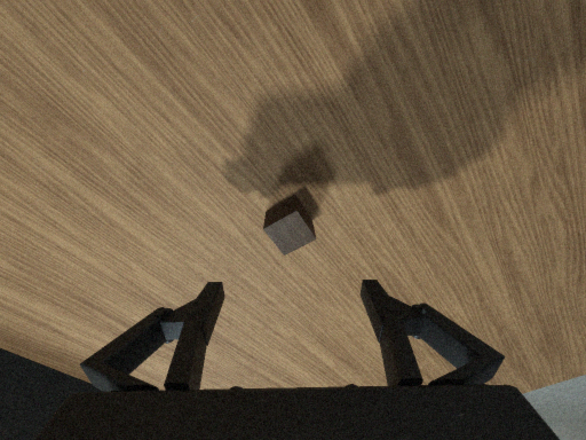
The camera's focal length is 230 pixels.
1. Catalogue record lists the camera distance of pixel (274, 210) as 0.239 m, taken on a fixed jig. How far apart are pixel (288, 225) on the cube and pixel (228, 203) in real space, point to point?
0.076 m
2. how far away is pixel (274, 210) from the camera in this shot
0.239 m
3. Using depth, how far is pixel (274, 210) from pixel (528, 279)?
0.369 m
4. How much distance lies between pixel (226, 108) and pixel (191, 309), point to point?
0.165 m
